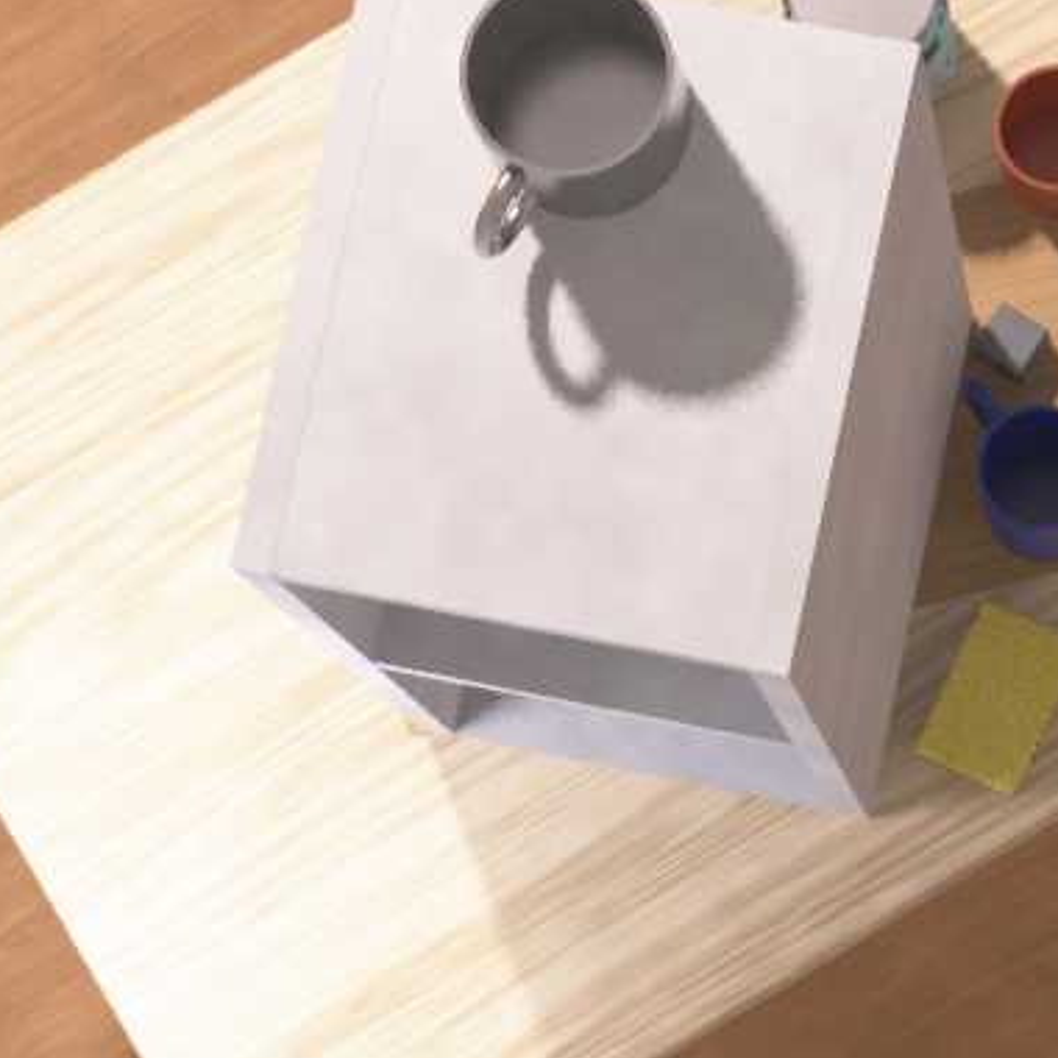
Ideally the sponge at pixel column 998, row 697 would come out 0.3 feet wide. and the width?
Approx. 0.2 feet.
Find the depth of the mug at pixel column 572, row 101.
Approx. 7.6 feet.
